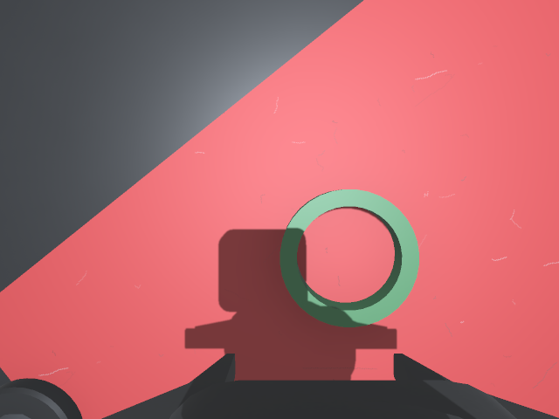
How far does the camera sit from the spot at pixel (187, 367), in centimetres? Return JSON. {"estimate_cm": 35.7}
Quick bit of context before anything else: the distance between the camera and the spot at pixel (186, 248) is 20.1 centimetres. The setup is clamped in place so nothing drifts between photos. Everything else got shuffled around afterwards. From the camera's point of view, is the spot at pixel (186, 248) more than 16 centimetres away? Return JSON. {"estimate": true}
